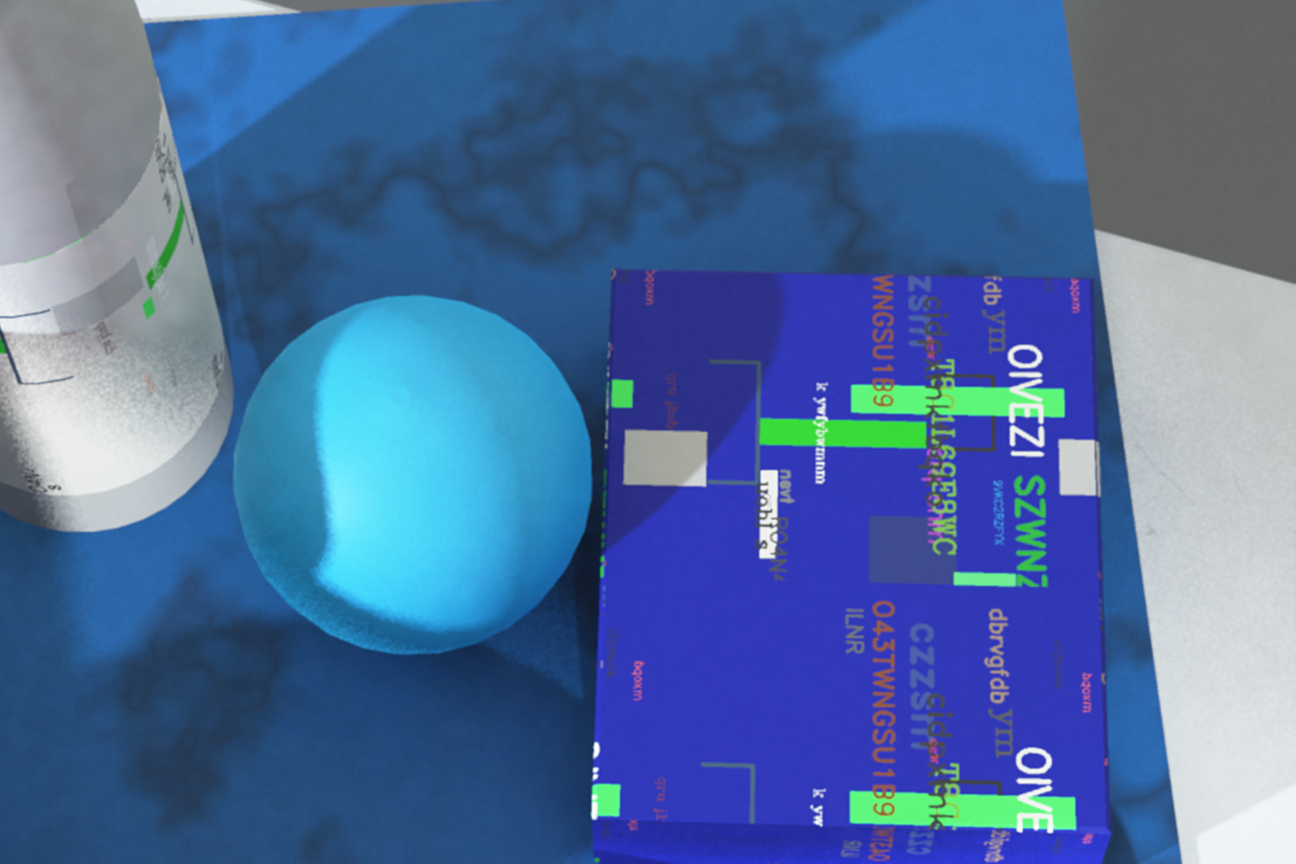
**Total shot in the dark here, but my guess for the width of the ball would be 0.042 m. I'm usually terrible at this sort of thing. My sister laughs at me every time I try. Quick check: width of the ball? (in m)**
0.056 m

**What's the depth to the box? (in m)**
0.546 m

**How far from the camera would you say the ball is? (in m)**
0.527 m

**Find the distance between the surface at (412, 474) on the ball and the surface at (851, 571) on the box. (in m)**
0.072 m

